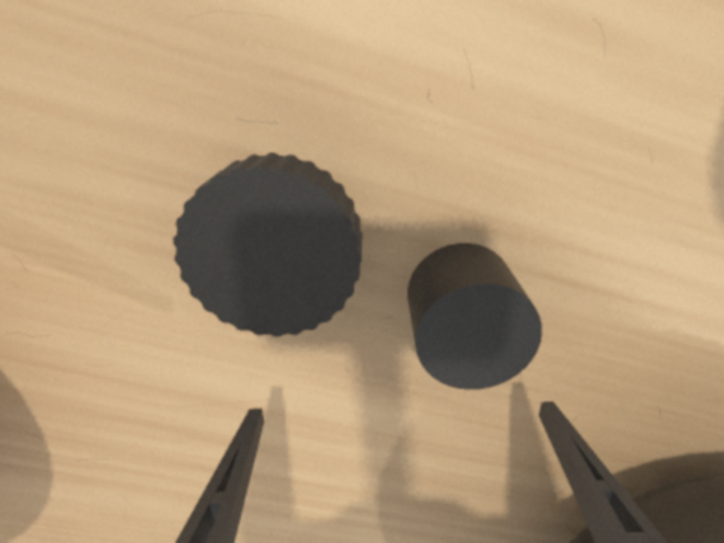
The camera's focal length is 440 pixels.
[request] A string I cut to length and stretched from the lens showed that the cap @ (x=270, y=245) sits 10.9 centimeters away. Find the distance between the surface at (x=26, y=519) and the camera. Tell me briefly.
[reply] It's 17.9 centimeters away.
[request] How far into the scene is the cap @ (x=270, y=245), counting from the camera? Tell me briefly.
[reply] 10.9 centimeters, going by the figure you gave.
